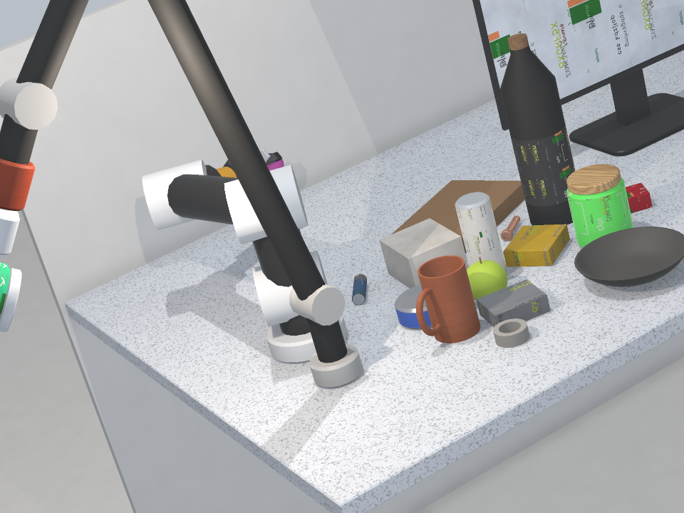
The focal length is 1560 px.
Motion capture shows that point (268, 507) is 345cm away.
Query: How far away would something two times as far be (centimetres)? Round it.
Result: It works out to 690cm.
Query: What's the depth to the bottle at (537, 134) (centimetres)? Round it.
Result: It's 274cm away.
